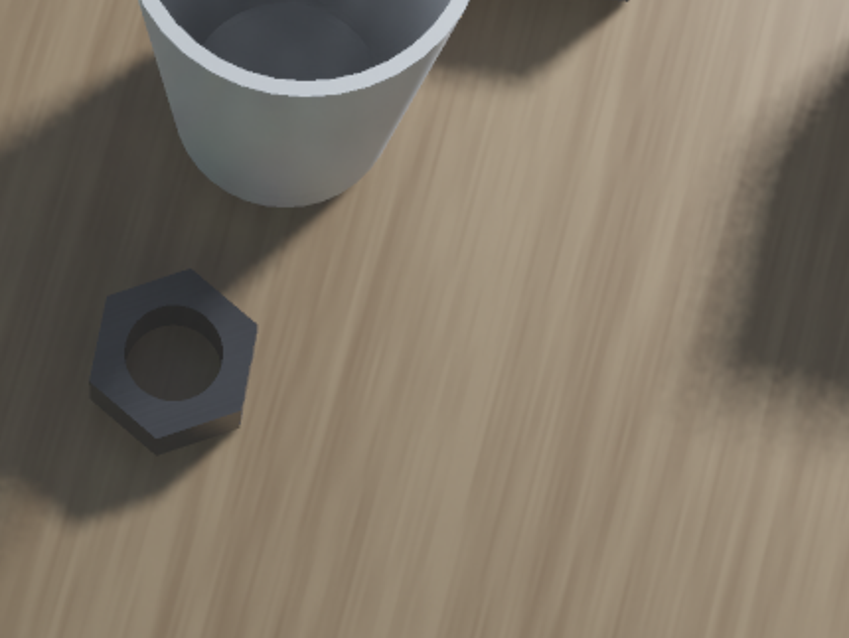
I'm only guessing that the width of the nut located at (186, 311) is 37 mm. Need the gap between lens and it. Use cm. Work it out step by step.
Physical size: about 3.1 cm
Edge pixels: (98, 347), (247, 377)
Size in the image = sqrt((247 - 98)^2 + (377 - 347)^2) = 152 px
Focal length: about 3710 px
Depth = focal length * physical size / size in the image = 3710 * 3.1 / 152 = 75.7 cm
